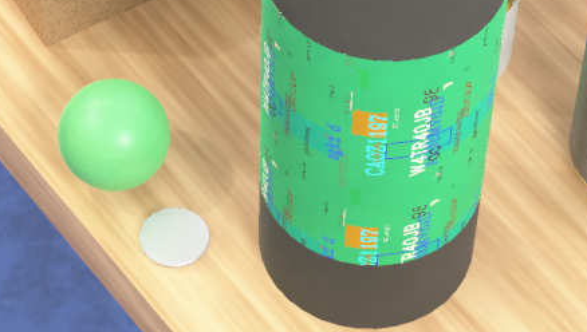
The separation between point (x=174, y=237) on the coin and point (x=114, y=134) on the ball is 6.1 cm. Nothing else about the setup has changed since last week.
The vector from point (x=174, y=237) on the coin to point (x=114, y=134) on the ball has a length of 6.1 cm.
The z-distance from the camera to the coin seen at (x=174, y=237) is 121.3 cm.
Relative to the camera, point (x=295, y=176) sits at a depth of 111.2 cm.
